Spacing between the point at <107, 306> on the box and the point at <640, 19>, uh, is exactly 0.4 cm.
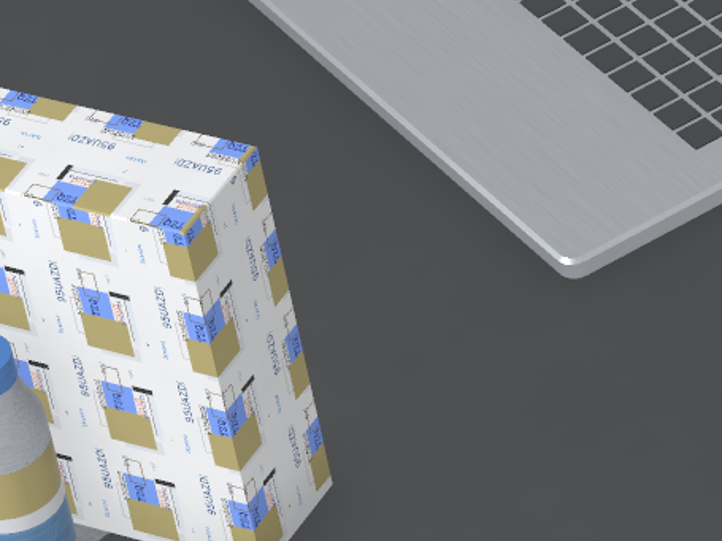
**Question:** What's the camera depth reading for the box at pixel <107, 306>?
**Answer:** 3.04 m

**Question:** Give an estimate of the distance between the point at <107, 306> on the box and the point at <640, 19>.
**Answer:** That 0.4 cm doesn't fit this picture. I'd estimate 0.4 m.

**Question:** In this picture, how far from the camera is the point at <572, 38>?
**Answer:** 3.33 m

